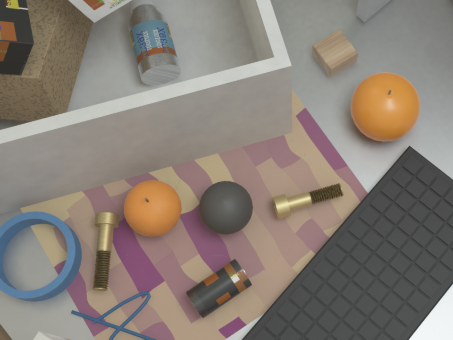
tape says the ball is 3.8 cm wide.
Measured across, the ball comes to 3.8 cm.
